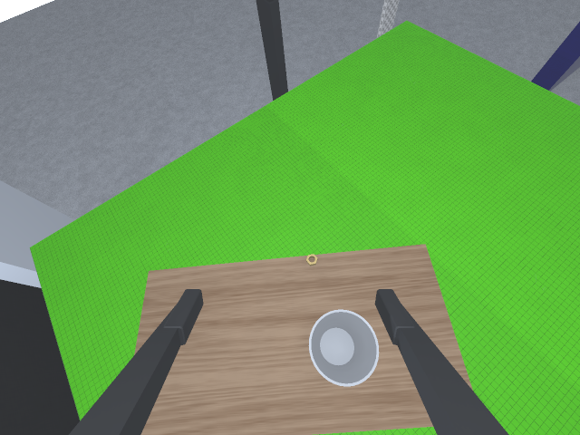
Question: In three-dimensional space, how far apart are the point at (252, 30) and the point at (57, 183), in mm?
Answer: 1991 millimeters

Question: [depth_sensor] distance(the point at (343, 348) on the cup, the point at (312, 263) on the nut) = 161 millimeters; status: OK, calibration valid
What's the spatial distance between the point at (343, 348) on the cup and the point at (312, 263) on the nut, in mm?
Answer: 161 millimeters

